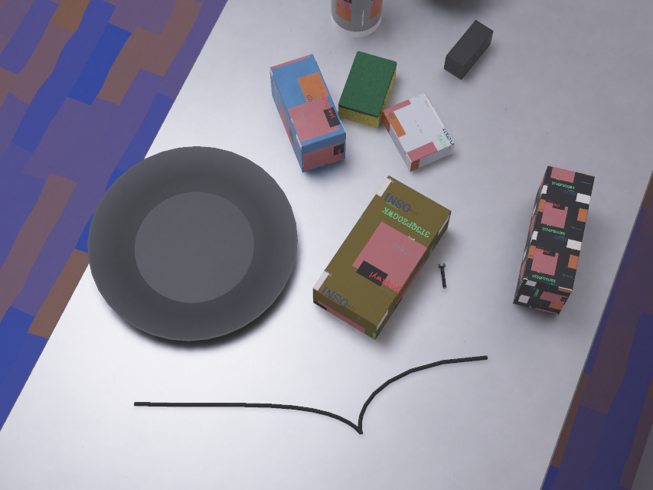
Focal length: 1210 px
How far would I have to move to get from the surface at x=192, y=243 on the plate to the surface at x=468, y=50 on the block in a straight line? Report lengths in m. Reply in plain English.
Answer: They're about 0.4 metres apart.
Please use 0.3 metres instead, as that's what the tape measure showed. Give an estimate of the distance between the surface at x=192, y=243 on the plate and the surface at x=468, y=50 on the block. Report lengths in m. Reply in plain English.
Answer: The stated value is 0.3 metres.
